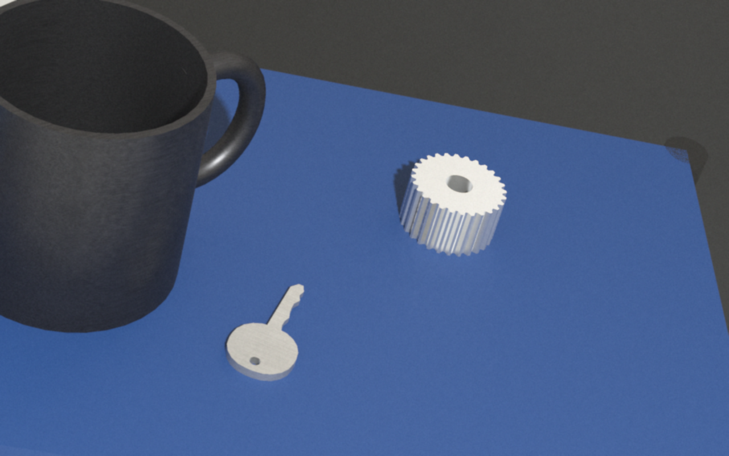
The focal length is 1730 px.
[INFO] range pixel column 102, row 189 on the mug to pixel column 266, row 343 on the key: 0.09 m
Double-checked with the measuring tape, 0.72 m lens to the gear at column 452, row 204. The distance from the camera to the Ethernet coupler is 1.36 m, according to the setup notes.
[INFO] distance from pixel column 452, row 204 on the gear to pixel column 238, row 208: 0.09 m
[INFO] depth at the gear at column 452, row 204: 0.72 m
